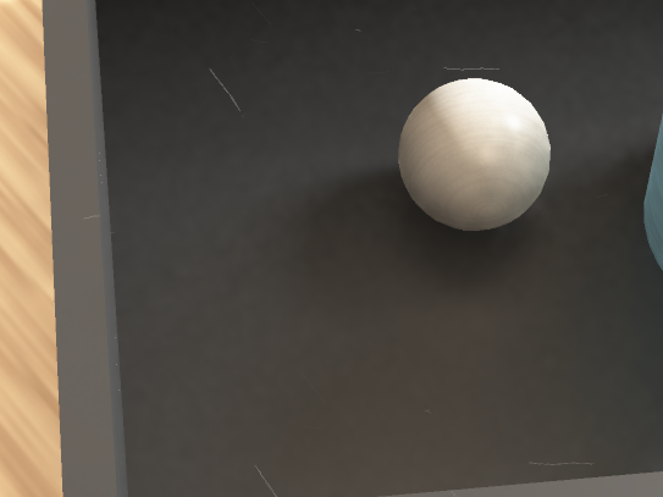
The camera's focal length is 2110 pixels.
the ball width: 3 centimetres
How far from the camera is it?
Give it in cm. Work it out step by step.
Actual span = 3.0 cm (from the question)
Edges: (421, 101), (528, 208)
Apparent span = sqrt((528 - 421)^2 + (208 - 101)^2) = 151 px
Distance from the camera = focal length * actual span / apparent span = 2110 * 3.0 / 151 = 41.9 cm
